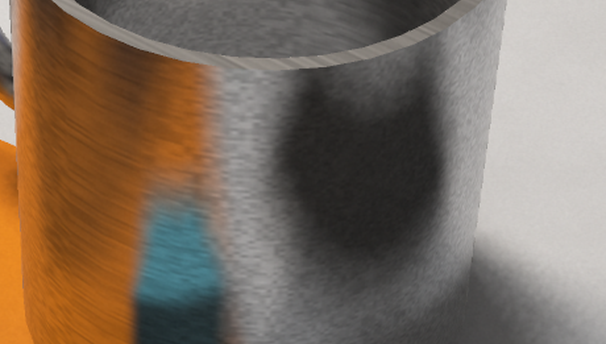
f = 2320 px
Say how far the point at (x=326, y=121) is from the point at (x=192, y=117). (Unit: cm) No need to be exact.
2 centimetres.
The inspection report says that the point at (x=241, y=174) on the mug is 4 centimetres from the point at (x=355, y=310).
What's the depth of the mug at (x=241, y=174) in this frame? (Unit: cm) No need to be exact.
37 centimetres.
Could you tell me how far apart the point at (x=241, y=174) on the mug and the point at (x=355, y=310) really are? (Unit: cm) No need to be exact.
4 centimetres.
